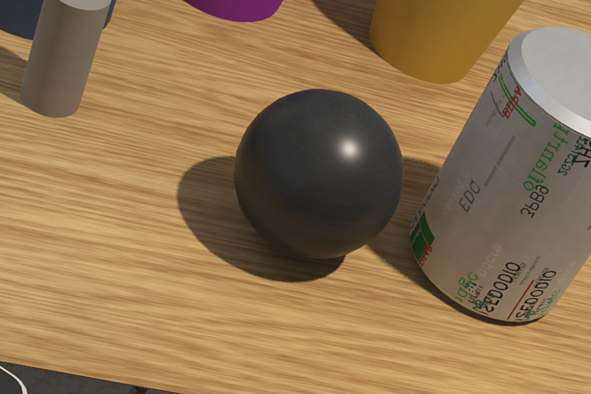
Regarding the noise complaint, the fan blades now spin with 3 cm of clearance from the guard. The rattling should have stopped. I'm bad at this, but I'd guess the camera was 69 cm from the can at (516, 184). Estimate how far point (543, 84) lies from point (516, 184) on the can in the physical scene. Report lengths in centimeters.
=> around 4 cm
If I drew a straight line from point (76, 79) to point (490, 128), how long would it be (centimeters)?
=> around 18 cm
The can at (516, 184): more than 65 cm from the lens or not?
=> no
